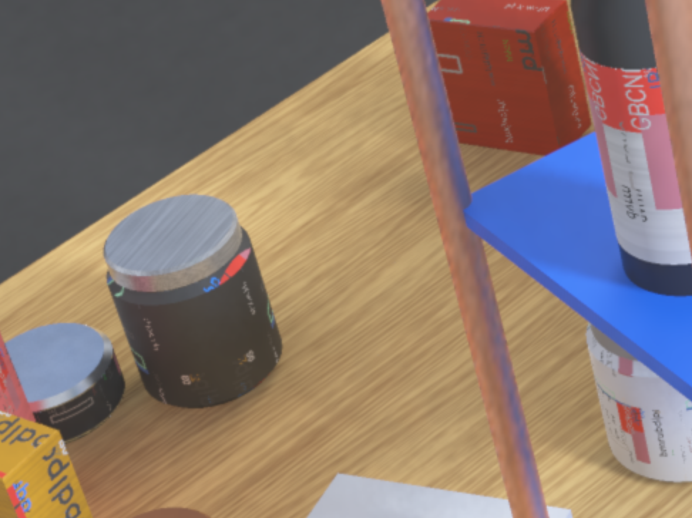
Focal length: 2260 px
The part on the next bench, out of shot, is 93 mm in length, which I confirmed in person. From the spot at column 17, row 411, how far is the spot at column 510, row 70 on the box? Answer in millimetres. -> 390 mm.
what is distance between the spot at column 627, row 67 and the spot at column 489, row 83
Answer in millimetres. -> 657 mm.
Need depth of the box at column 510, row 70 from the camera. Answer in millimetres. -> 1432 mm.
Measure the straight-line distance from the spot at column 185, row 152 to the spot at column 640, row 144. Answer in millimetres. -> 2062 mm.
